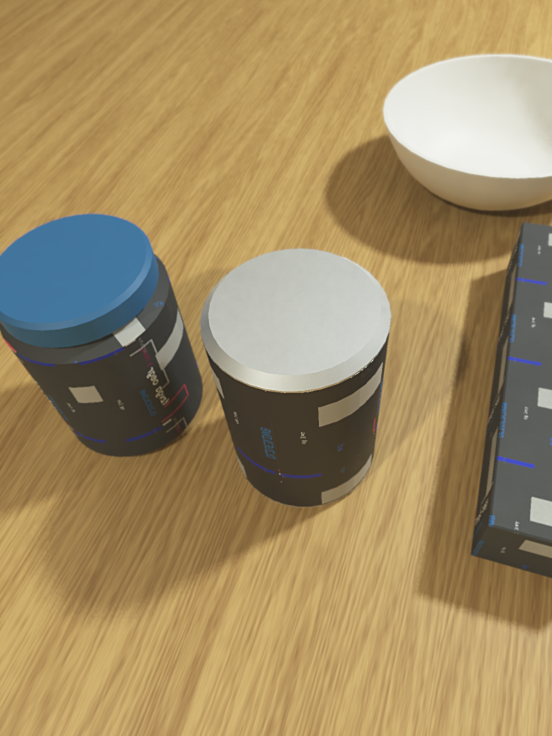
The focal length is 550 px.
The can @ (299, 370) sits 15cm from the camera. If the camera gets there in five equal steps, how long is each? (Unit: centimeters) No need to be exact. 3cm
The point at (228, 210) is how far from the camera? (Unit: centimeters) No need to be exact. About 34cm
